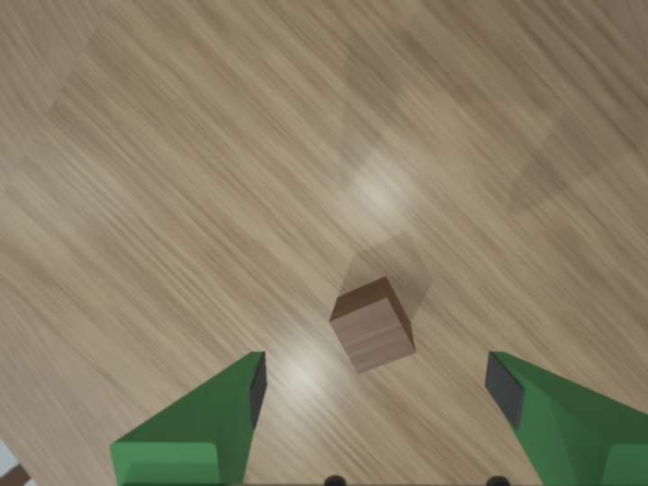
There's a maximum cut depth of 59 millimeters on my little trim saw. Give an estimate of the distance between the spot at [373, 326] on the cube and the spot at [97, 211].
197 millimeters
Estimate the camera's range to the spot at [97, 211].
217 millimeters
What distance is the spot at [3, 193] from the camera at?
227 millimeters
